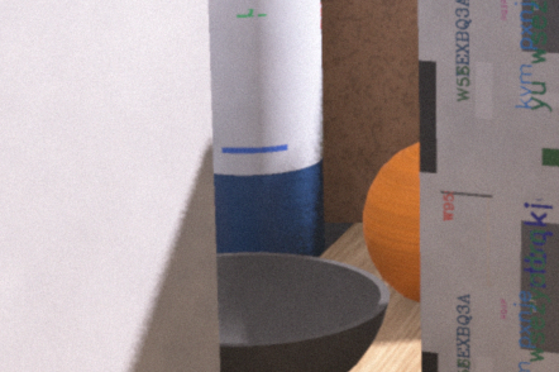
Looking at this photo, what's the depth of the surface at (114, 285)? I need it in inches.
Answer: 23.5 in, roughly.
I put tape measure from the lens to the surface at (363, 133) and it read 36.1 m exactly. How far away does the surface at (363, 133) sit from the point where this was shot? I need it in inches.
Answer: About 36.1 in, going by the photo. Is 36.1 m a typo?
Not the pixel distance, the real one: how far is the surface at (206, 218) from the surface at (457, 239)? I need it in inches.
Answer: The distance is about 3.1 in.
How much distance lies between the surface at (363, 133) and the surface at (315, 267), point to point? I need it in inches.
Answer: approx 6.6 in
